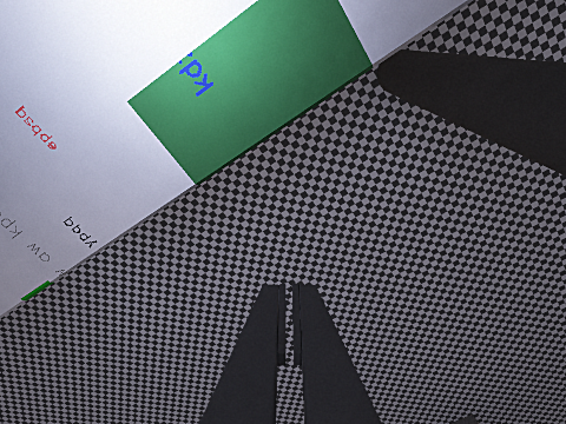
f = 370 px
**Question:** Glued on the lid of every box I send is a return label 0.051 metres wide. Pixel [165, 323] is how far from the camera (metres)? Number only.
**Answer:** 1.073

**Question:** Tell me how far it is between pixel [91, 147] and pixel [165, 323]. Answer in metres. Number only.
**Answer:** 0.983

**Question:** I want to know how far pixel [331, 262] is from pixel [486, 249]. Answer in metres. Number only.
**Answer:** 0.413

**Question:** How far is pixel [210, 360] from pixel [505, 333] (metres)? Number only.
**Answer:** 0.895

